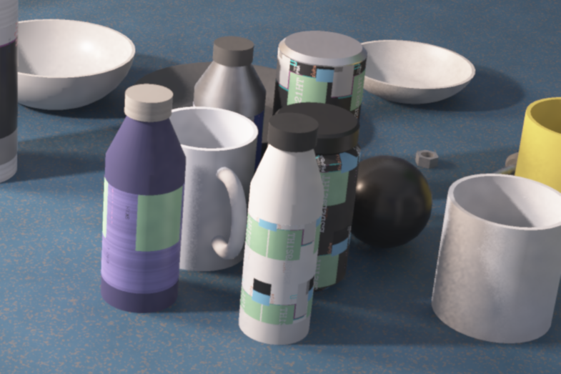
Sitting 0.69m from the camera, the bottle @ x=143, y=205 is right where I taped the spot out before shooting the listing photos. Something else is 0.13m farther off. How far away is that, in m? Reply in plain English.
Going by the figure you gave, it's 0.82m.
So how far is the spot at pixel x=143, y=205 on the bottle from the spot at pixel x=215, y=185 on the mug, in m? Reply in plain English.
It comes to 0.063m.
